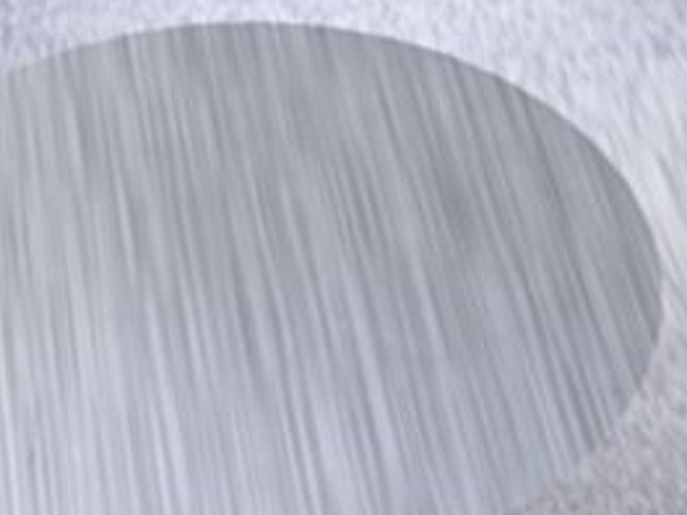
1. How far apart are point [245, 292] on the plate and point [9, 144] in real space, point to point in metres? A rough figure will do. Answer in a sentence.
I get 0.06 m.
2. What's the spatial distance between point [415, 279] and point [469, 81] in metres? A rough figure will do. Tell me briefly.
Looks like 0.06 m.
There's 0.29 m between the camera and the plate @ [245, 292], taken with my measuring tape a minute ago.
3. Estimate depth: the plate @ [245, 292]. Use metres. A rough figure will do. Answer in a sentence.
That's 0.29 m.
